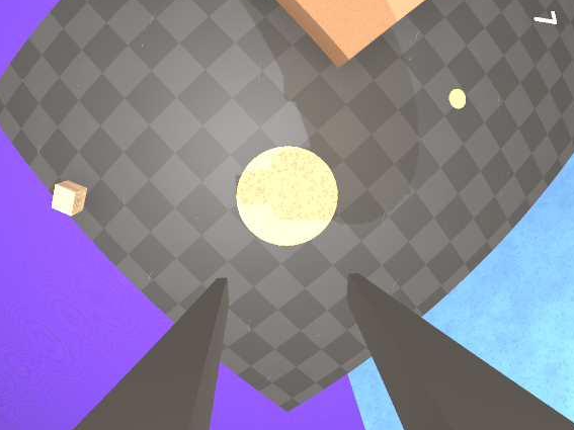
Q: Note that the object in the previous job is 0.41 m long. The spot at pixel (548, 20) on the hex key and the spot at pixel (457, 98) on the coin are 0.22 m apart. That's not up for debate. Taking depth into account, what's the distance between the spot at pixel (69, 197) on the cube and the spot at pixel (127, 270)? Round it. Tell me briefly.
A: 0.11 m
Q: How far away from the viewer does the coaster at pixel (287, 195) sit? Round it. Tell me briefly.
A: 0.37 m from the camera.
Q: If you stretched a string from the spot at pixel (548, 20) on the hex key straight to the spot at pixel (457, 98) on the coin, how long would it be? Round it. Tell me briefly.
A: I get 0.22 m.
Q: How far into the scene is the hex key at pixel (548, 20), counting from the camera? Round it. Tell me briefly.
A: It's 0.33 m away.
